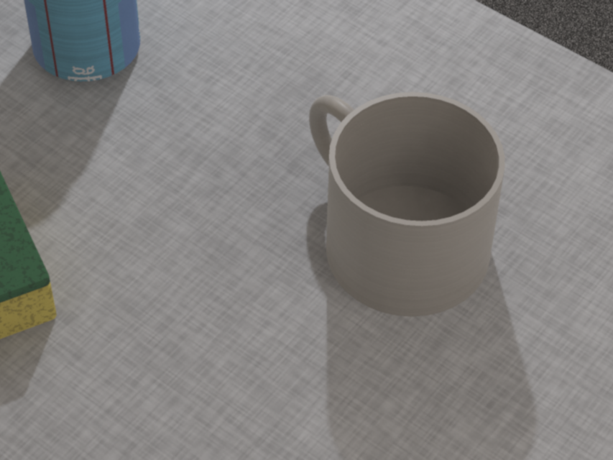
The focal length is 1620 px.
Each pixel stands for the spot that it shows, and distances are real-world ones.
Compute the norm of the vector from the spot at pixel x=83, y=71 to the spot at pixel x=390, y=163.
Somewhere around 19.6 centimeters.

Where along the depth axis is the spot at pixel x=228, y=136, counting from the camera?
95 centimeters or so.

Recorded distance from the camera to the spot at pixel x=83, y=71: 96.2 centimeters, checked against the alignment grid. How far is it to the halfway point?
It works out to 48.1 centimeters.

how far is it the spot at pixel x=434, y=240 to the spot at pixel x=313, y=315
9 centimeters

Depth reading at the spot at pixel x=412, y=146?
The depth is 89.7 centimeters.

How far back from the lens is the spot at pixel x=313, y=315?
That's 87.2 centimeters.

